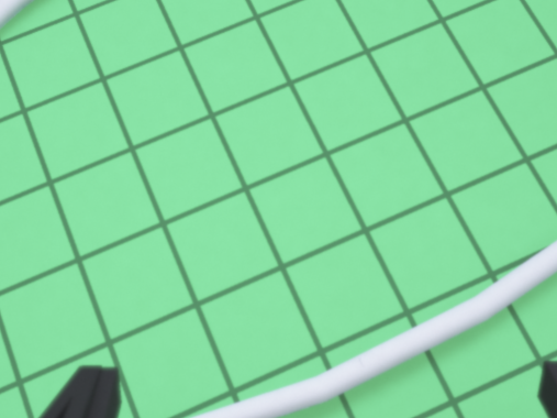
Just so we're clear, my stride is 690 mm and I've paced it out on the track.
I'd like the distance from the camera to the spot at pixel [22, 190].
157 mm.
